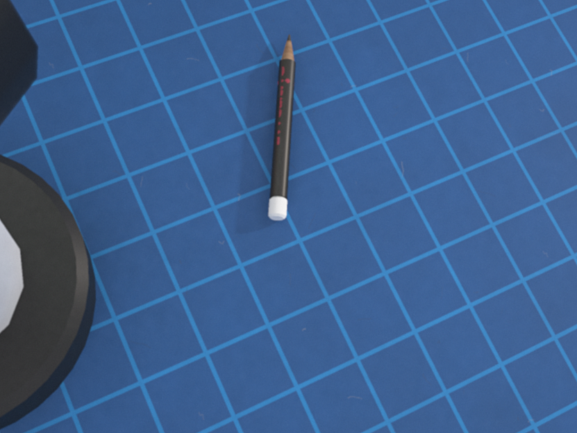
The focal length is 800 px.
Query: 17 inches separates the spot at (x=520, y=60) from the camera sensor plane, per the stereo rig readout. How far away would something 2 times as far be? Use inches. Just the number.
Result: 34
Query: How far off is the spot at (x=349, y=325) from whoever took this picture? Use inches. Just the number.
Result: 14.7
